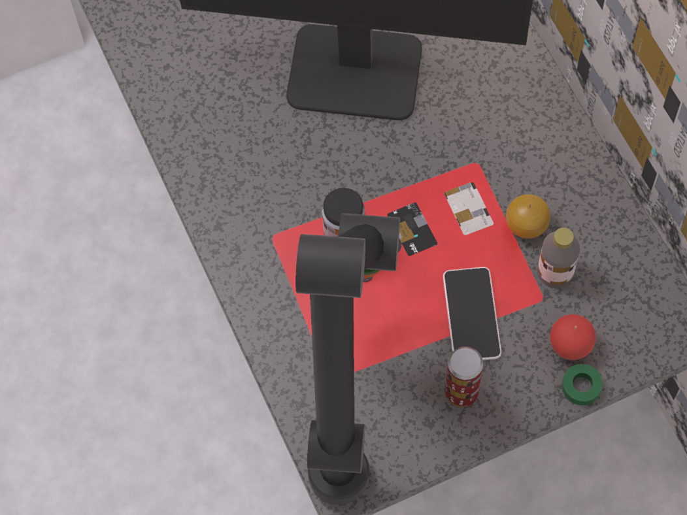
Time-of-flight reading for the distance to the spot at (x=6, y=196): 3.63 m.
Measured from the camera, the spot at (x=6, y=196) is 3.63 m away.
